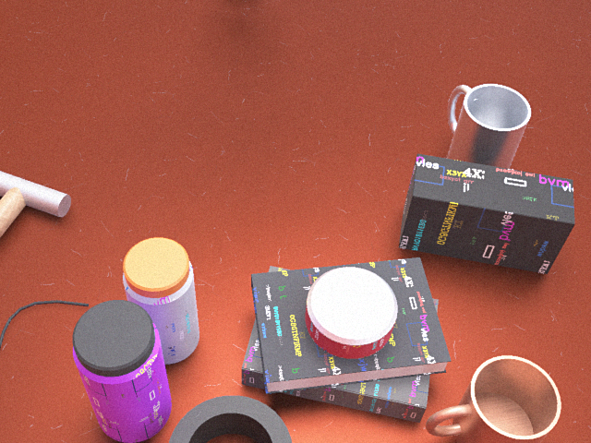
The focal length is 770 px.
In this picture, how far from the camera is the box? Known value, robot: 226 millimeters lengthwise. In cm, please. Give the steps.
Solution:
Real span ≈ 22.6 cm (as stated)
Edge pixels: (405, 200), (572, 229)
Apparent span = √((572 - 405)² + (229 - 200)²) = 169 px
Depth = focal length · real span / apparent span = 770 · 22.6 / 169 = 103.0 cm
